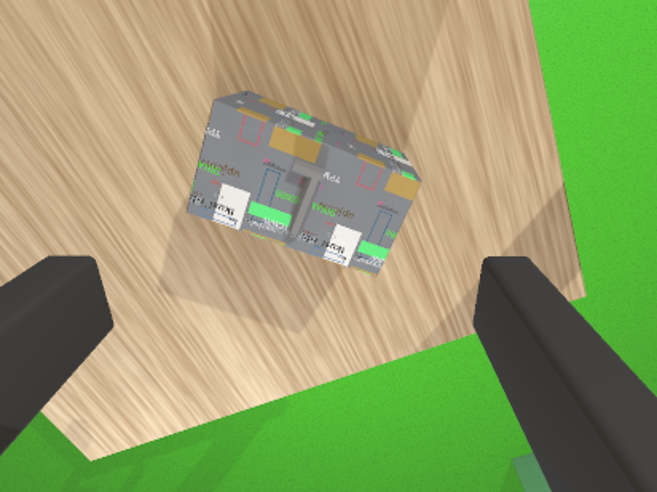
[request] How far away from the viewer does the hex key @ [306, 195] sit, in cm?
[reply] 21.6
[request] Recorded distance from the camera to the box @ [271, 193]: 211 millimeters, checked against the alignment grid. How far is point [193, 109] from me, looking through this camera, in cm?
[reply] 26.7
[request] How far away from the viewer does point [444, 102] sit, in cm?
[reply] 25.6
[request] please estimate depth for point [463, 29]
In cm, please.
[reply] 23.8
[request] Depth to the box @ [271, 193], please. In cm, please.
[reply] 21.1
